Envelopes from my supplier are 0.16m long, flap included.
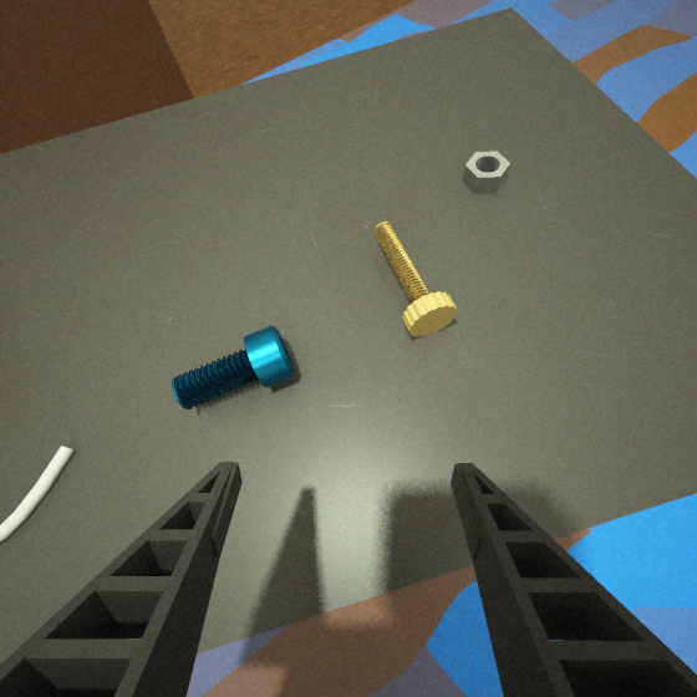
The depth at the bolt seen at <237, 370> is 0.2m.
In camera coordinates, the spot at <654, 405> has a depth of 0.19m.
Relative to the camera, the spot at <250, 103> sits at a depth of 0.34m.
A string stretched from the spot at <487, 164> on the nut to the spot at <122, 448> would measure 0.3m.
